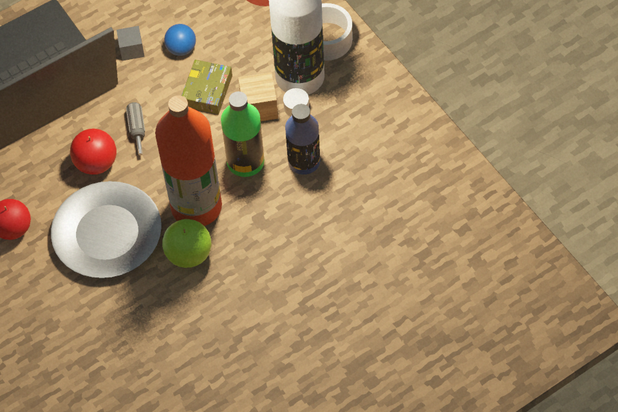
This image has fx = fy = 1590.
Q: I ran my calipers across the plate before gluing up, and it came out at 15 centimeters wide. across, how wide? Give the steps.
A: Actual size: about 15.0 cm (given)
Answer: 15.0 cm
